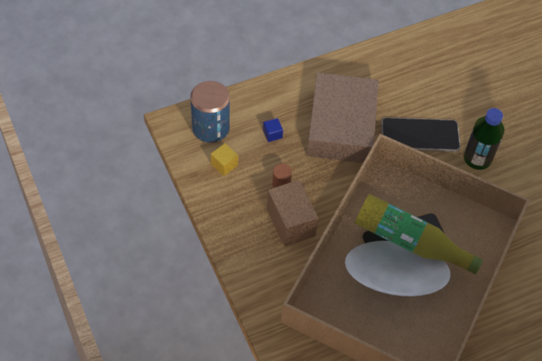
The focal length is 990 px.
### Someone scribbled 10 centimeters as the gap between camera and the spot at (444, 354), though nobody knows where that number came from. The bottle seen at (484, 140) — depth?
Approximately 183 centimeters

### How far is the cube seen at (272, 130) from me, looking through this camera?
Approximately 191 centimeters

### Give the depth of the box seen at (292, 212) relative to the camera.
Approximately 176 centimeters

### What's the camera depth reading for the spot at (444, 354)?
Approximately 170 centimeters

